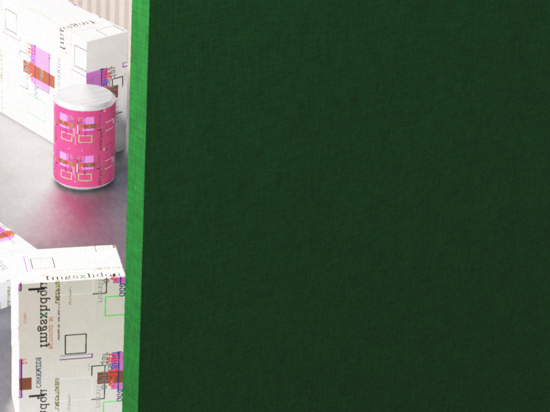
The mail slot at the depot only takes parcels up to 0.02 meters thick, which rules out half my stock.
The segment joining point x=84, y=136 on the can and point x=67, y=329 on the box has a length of 0.51 meters.
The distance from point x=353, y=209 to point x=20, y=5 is 0.88 meters.
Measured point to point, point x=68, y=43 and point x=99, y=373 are 0.62 meters apart.
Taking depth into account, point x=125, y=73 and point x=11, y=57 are 0.17 meters apart.
